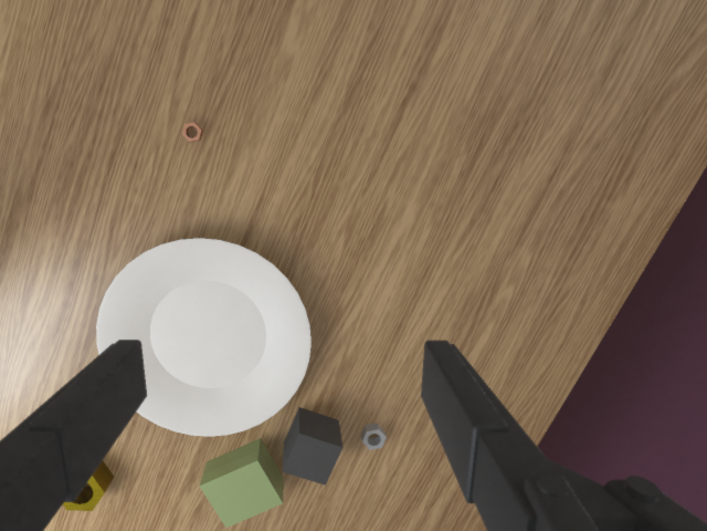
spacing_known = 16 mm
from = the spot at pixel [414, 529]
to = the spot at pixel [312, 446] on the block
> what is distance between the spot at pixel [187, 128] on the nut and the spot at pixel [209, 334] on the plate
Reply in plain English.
I'd say 16.5 cm.
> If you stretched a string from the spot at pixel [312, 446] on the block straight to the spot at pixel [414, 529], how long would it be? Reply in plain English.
16 mm can't be right. It looks like about 16.5 cm.
